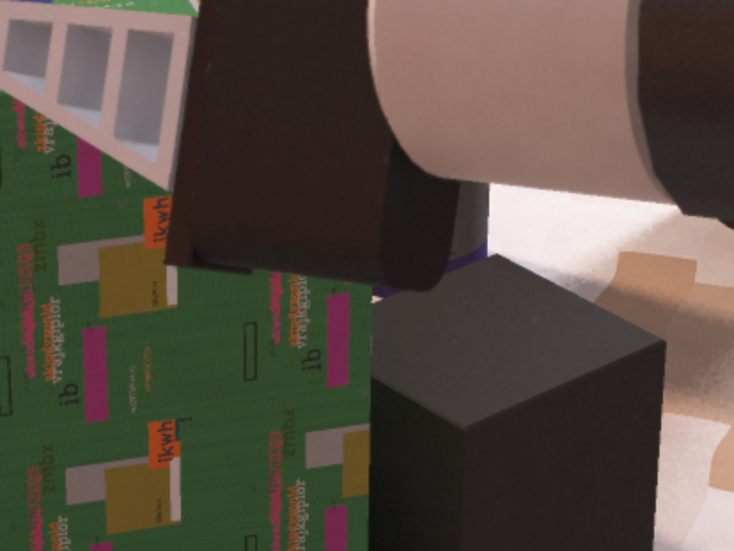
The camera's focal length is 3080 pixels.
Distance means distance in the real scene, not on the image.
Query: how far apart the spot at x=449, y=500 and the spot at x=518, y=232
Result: 269 mm
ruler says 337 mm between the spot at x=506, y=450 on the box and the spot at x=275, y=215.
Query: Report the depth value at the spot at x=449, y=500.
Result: 862 mm
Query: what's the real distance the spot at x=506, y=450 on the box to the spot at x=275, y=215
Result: 337 mm
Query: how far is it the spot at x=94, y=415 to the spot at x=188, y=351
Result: 29 mm
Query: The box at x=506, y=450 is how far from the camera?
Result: 862 mm
